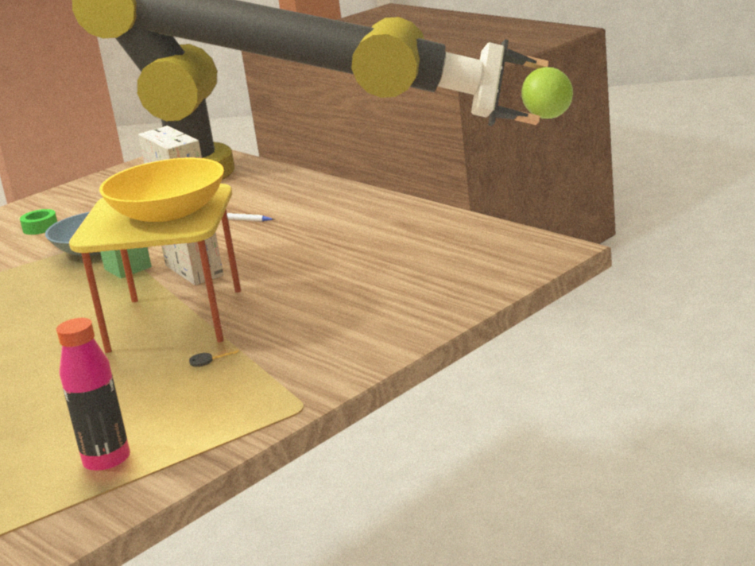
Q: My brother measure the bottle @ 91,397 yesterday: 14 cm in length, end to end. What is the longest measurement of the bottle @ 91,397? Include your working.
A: True span = 14.0 cm (given)
Answer: 14.0 cm
